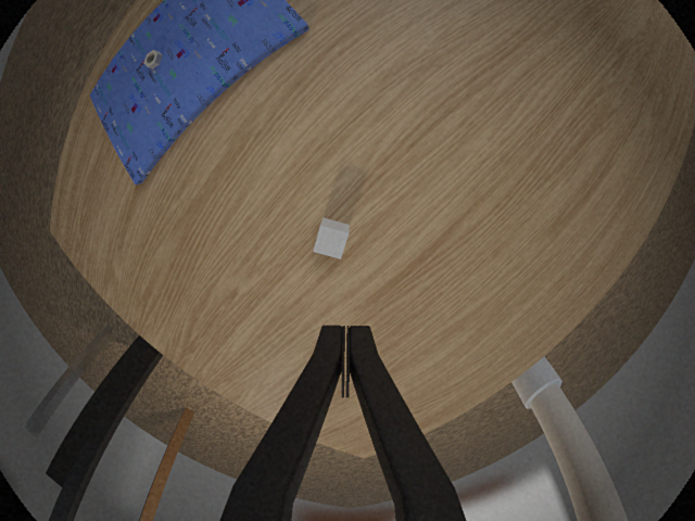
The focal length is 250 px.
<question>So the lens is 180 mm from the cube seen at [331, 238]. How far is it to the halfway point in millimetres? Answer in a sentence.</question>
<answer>Going by the figure you gave, it's 90 mm.</answer>
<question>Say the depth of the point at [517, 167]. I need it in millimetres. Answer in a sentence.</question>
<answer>The point at [517, 167] sits 174 mm from the camera.</answer>
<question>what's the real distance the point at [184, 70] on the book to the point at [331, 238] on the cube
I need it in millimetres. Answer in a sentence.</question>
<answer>Taking depth into account, the point at [184, 70] on the book and the point at [331, 238] on the cube are 187 mm apart.</answer>
